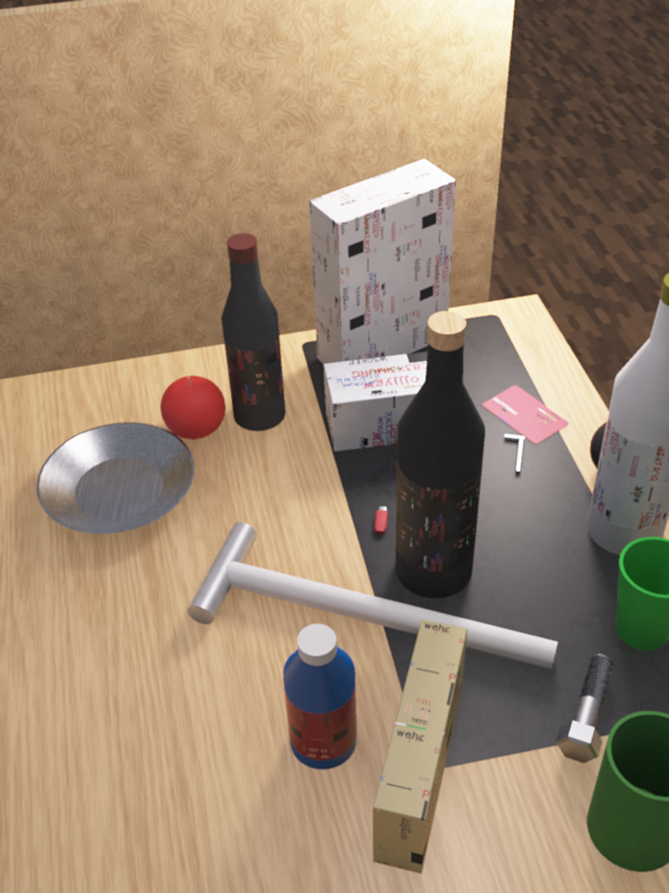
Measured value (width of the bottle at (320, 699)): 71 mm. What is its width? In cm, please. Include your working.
Physical size = 7.1 cm (as stated)
So the width is 7.1 cm.
